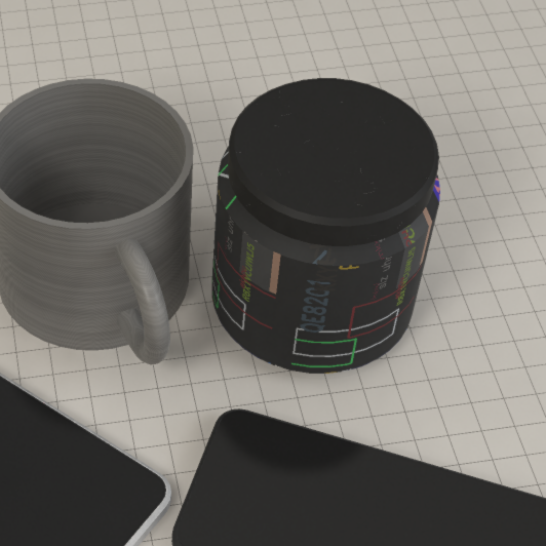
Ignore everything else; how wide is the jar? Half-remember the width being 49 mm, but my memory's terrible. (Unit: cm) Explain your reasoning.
Distance ~ 52.6 cm
Opposite edges: (216, 199), (427, 251)
Apparent size = sqrt((427 - 216)**2 + (251 - 199)**2) = 217 px
Focal length ~ 1350 px
True size = distance * apparent size / focal length = 52.6 * 217 / 1350 = 8.5 cm
